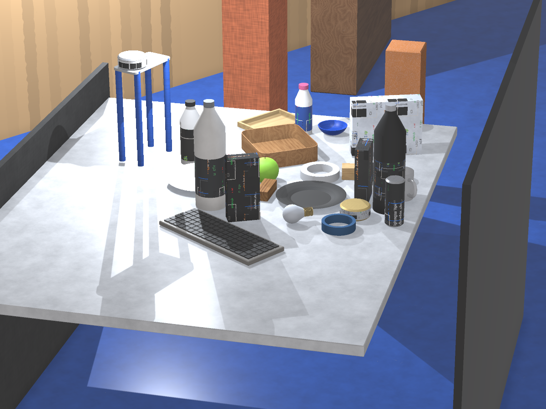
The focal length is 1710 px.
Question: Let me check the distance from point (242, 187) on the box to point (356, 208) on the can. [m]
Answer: 0.32

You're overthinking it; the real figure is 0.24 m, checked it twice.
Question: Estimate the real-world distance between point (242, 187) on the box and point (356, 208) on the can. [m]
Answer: 0.24

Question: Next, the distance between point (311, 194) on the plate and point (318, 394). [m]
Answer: 0.49

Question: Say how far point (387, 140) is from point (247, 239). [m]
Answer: 0.36

